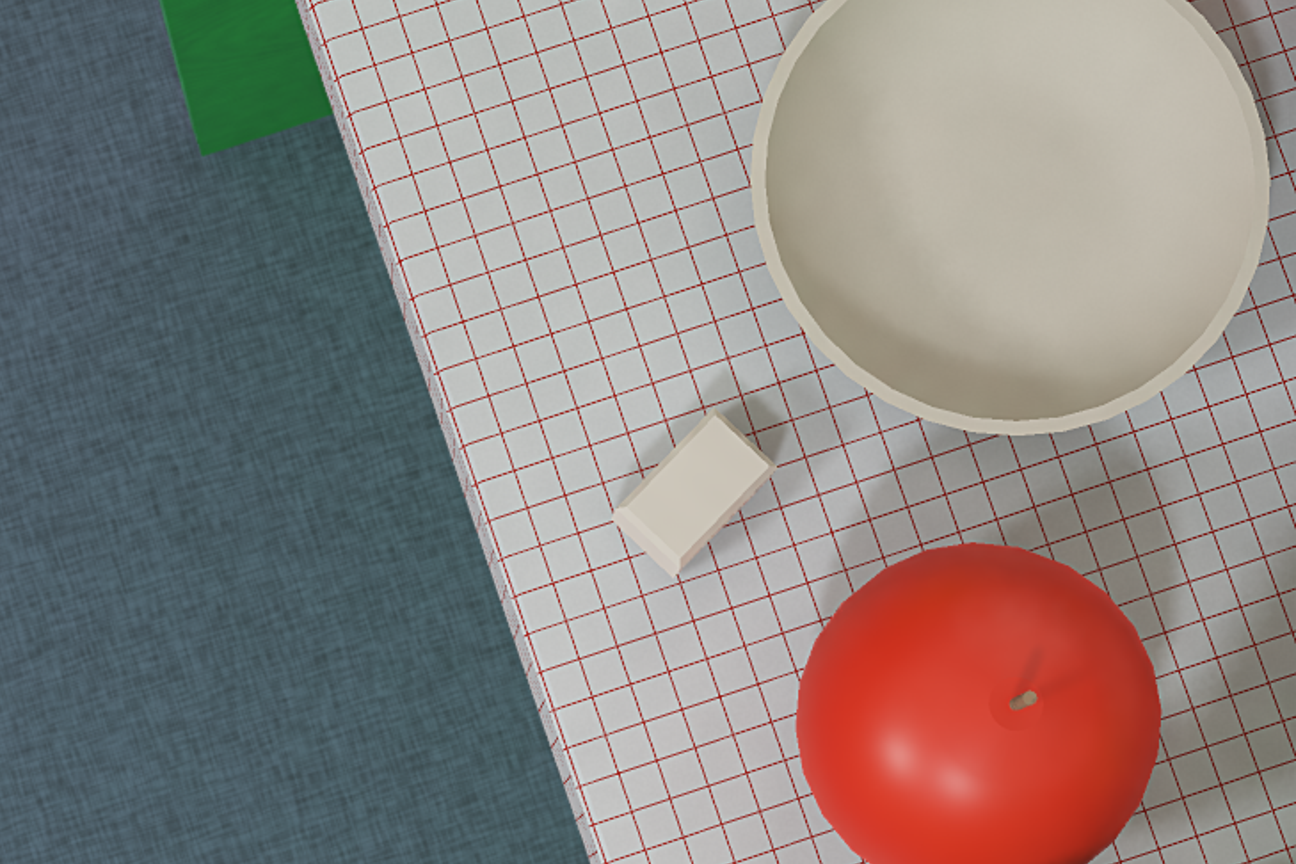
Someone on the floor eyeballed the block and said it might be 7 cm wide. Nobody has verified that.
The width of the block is 2 cm.
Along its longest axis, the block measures 3 cm.
